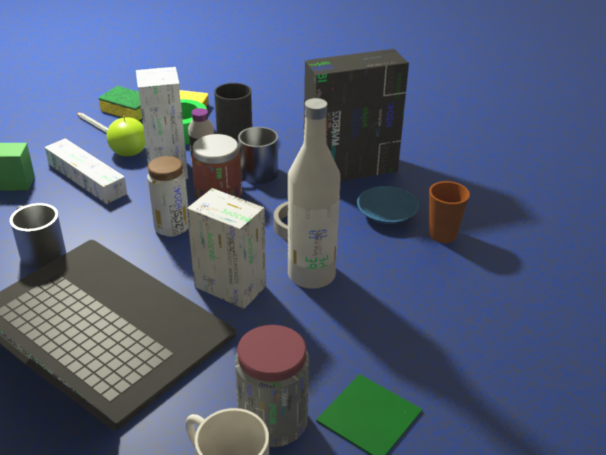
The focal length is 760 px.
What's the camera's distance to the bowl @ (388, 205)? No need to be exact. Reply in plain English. The bowl @ (388, 205) has a depth from the camera of 54 inches.
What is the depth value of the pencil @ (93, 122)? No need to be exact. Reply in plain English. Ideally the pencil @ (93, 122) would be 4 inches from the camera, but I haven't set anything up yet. The depth at the pencil @ (93, 122) is 62 inches.
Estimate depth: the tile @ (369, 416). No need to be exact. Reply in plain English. The depth at the tile @ (369, 416) is 39 inches.
